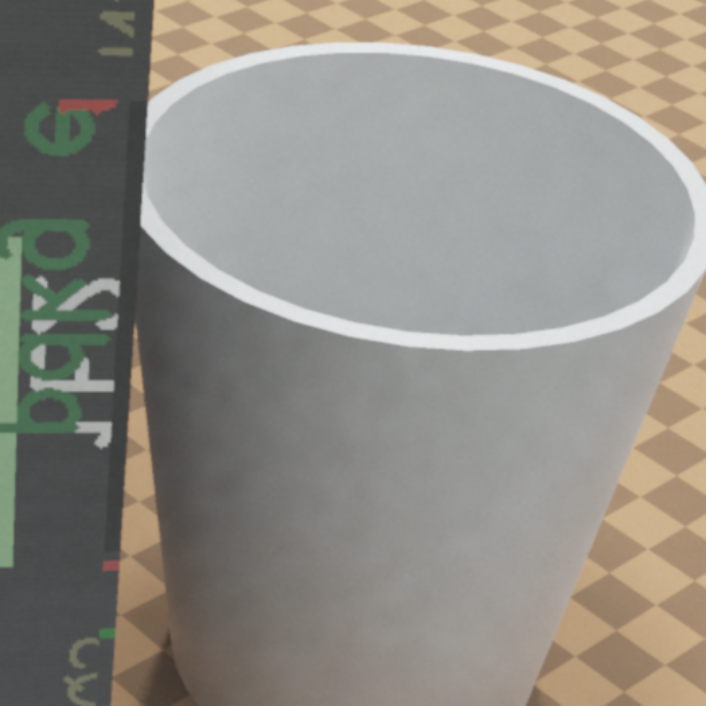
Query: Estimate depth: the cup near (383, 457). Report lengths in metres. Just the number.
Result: 0.279
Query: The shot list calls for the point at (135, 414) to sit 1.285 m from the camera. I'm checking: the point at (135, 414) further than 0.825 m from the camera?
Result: no
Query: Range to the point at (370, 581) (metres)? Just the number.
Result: 0.294
